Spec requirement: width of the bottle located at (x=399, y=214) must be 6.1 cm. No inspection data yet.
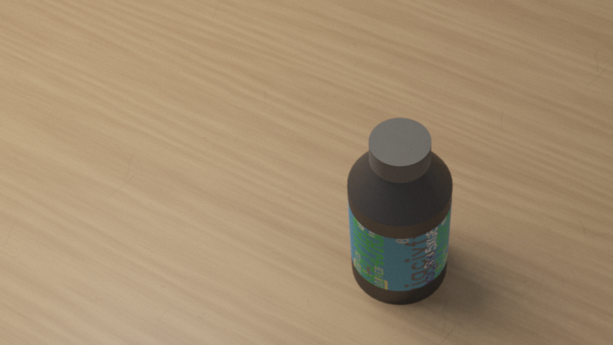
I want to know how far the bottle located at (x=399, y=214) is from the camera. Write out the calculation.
True size ≈ 5.1 cm
Opposite edges: (348, 211), (450, 211)
Size in the image = 450 - 348 = 102 px
Focal length ≈ 1020 px
Distance = focal length * true size / size in the image = 1020 * 5.1 / 102 = 51.0 cm
